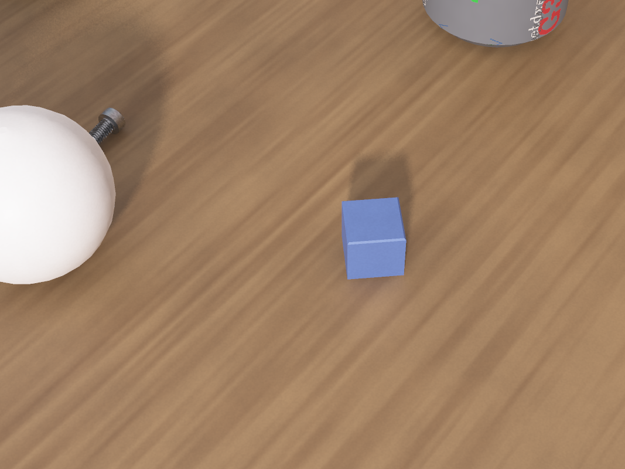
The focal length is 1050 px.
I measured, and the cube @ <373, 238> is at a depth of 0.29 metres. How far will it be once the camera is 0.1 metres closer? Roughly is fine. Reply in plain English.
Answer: That would be 0.19 metres.
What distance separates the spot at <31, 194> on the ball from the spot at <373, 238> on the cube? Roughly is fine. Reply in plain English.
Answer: It comes to 0.09 metres.
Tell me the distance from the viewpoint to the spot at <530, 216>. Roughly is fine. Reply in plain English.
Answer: The camera is 0.32 metres from the spot at <530, 216>.
